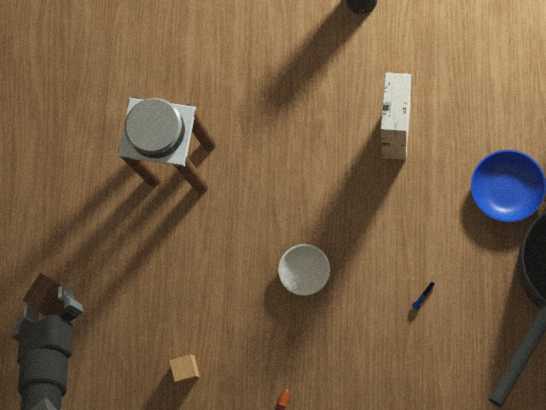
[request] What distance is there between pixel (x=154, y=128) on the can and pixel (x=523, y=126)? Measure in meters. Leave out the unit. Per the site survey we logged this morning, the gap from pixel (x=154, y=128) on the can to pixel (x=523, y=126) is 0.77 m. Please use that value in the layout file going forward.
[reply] 0.77
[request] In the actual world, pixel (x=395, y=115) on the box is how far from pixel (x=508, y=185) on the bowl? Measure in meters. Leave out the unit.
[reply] 0.33
